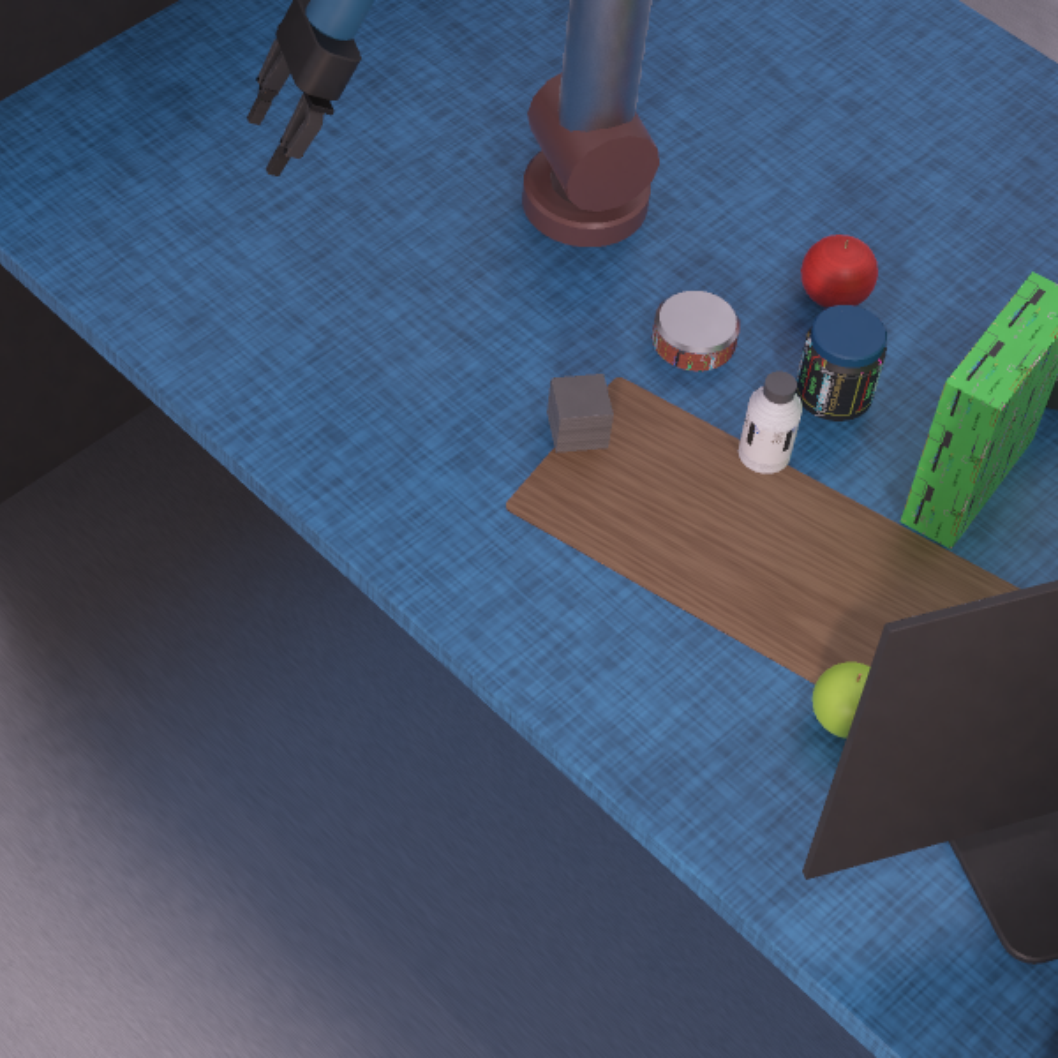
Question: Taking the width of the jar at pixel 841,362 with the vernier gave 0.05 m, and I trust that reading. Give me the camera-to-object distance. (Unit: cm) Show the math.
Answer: True size ≈ 5.0 cm (as stated)
Opposite edges: (802, 353), (879, 372)
Apparent size = √((879 - 802)² + (372 - 353)²) = 79 px
Focal length ≈ 2390 px
Depth = focal length · true size / apparent size = 2390 · 5.0 / 79 = 151.3 cm
